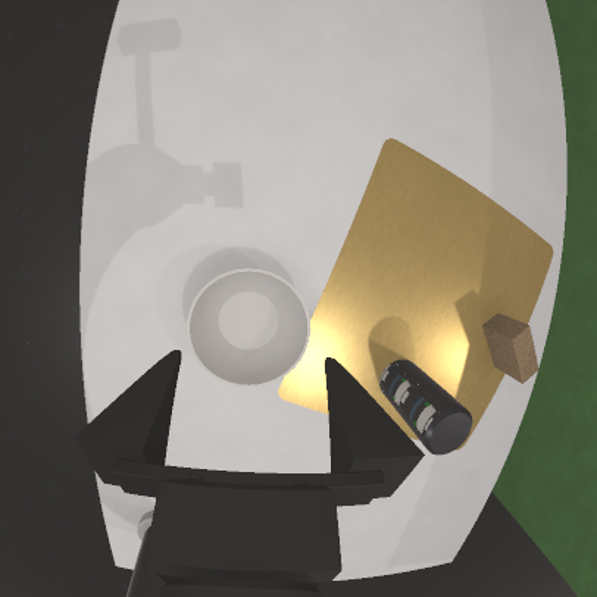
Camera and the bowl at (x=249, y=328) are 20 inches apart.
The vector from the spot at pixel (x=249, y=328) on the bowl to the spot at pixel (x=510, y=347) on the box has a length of 16 inches.
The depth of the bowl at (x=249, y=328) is 20 inches.
